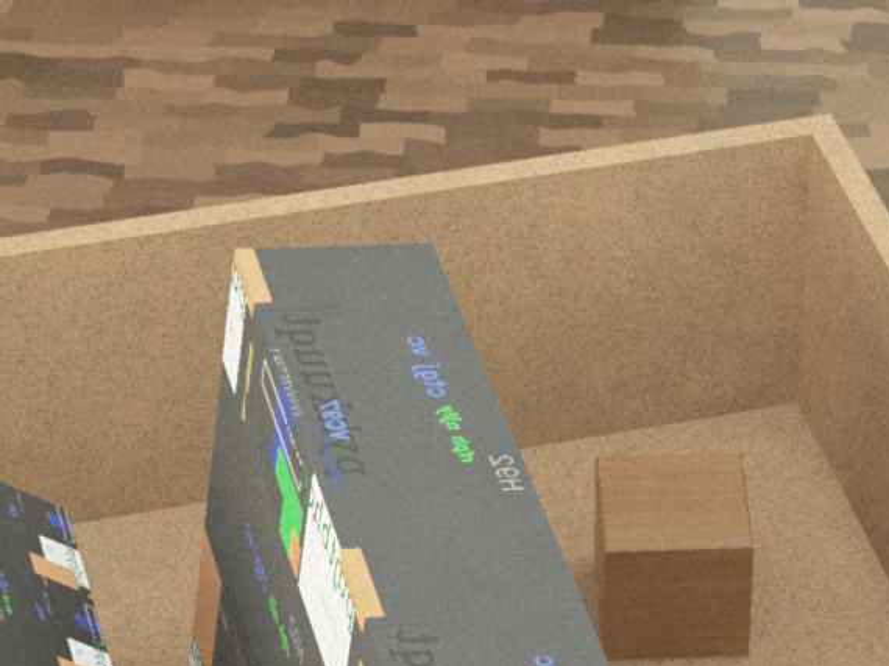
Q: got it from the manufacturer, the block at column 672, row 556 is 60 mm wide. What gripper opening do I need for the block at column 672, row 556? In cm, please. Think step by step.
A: Physical span ~ 6.0 cm (from the question)
No estimate is needed, so the answer is 6.0 cm.
